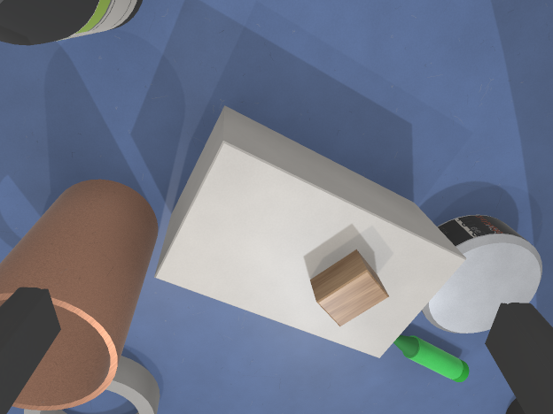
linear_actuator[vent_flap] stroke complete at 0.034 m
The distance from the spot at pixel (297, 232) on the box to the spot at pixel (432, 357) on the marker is 0.21 m.
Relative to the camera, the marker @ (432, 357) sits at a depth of 0.33 m.
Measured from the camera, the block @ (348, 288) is 0.19 m away.
